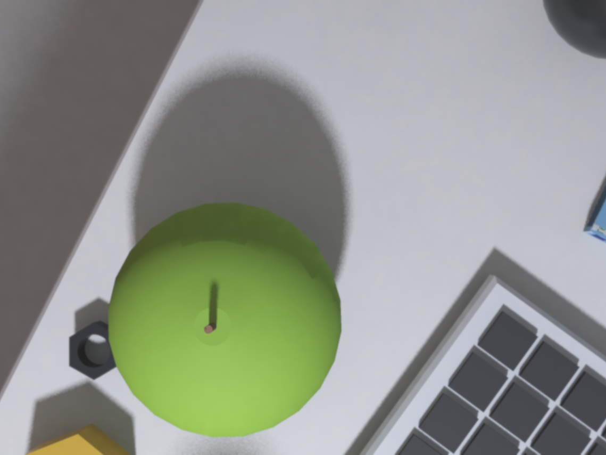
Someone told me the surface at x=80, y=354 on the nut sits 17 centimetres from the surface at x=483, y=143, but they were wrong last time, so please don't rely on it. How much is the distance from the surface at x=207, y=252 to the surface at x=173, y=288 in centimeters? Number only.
1.5
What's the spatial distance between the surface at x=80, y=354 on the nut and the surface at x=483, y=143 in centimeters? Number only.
17.9
